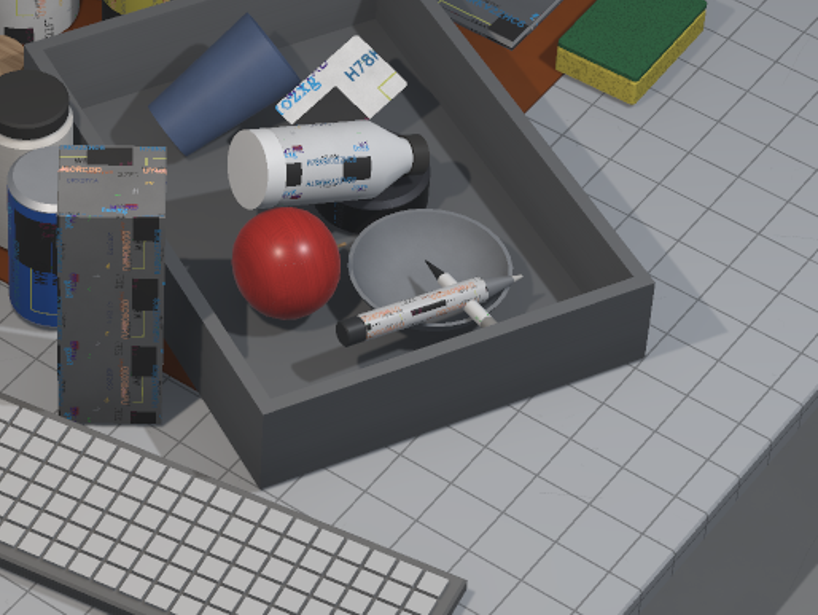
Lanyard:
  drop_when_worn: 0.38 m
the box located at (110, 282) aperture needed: 0.07 m
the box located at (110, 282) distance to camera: 2.59 m
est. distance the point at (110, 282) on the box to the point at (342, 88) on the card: 0.33 m
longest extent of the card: 0.07 m
